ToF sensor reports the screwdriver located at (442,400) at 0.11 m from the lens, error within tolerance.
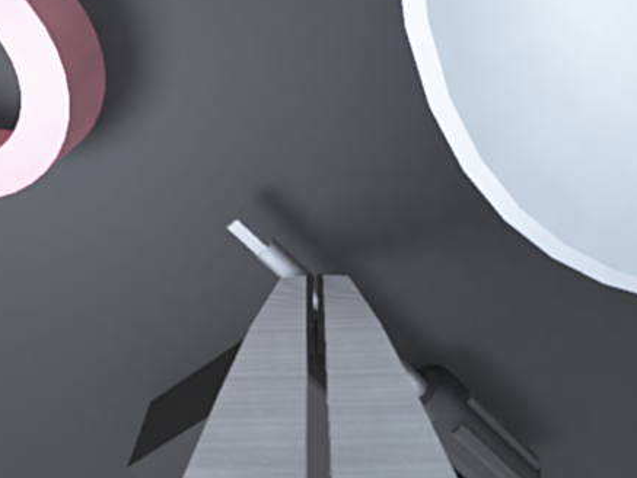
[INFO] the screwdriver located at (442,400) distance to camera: 0.11 m.
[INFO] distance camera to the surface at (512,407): 0.13 m.
